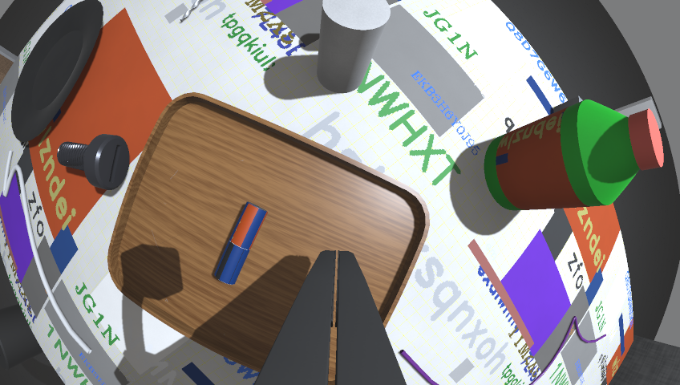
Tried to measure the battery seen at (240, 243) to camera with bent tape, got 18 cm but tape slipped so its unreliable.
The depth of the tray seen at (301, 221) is 15.9 cm.
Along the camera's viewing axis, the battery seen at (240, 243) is 14 cm out.
